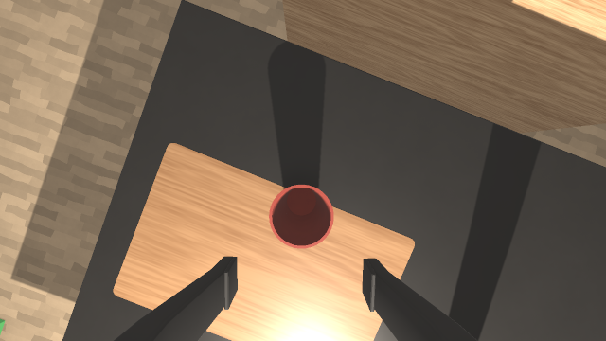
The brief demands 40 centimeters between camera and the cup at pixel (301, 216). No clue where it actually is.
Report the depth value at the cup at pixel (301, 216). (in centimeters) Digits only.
35.3
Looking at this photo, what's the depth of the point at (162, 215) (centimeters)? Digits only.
36
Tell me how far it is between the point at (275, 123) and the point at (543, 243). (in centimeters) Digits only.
42.1
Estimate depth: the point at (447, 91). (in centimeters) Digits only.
100.9
